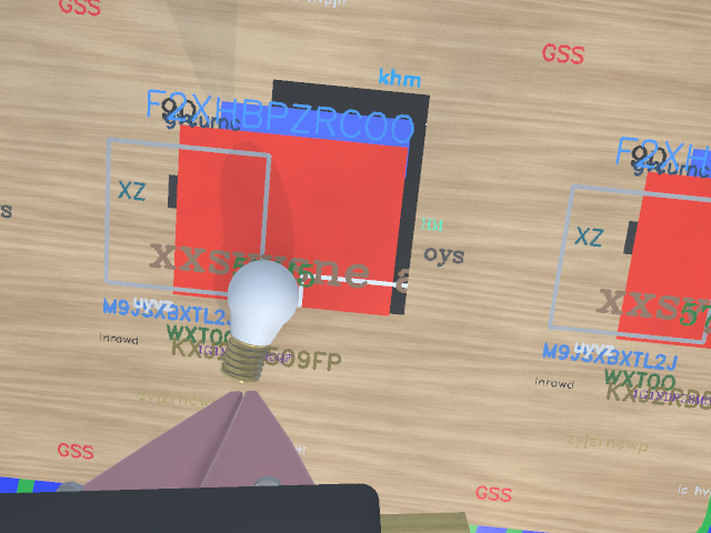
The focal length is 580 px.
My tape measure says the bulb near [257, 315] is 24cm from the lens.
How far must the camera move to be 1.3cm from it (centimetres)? 22.7cm
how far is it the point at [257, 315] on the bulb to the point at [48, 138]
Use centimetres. 12.6cm
